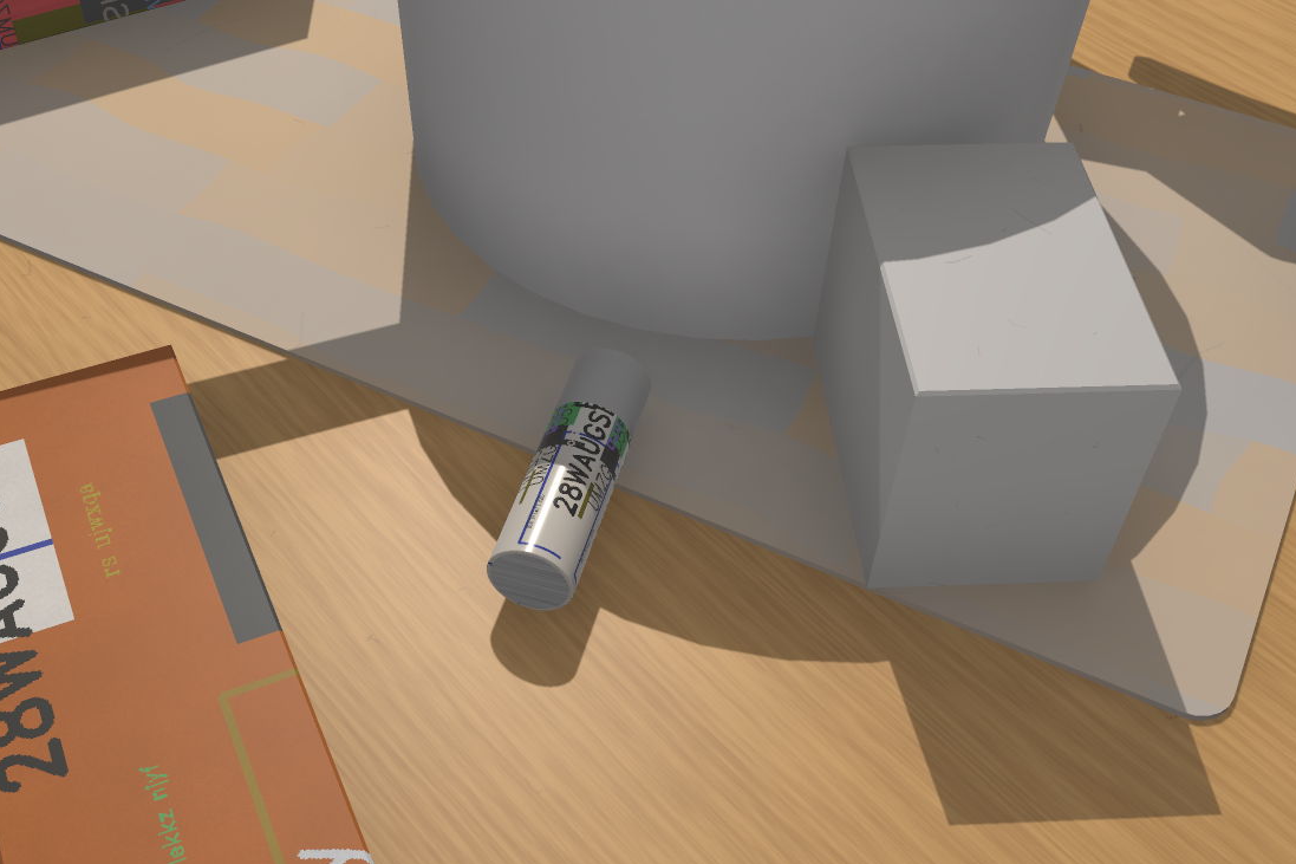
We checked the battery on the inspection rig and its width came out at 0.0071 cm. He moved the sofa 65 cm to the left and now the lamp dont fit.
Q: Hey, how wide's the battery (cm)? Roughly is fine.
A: That 0.0071 cm doesn't fit this picture. I'd estimate 2 cm.
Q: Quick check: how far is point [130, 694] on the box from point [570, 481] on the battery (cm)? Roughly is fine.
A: 11 cm
